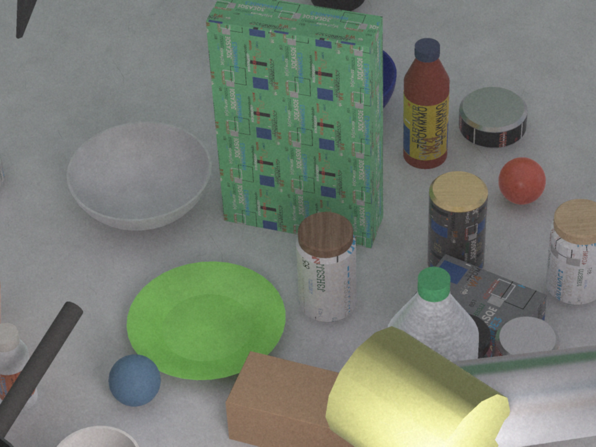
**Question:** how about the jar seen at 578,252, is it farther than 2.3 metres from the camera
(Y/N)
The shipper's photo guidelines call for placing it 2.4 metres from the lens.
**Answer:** N

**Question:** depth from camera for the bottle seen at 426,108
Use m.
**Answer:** 2.1 metres

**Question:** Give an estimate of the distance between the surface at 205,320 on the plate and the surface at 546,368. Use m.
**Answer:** 0.6 metres

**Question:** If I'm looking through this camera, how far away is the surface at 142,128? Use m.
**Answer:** 2.2 metres

